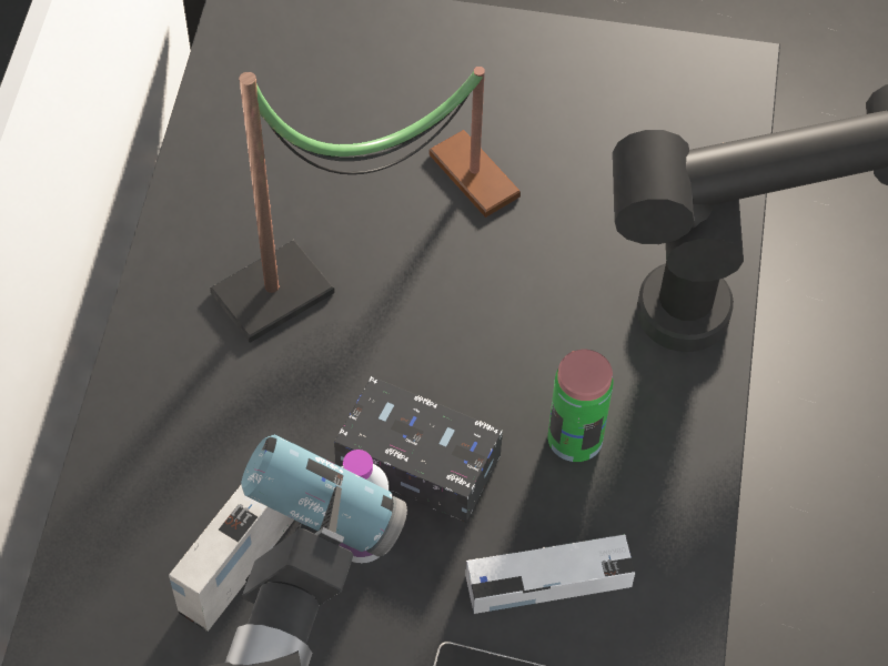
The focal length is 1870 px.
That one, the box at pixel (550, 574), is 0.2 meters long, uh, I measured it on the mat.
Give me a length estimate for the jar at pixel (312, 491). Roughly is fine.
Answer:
0.2 meters
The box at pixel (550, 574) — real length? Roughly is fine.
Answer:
0.2 meters
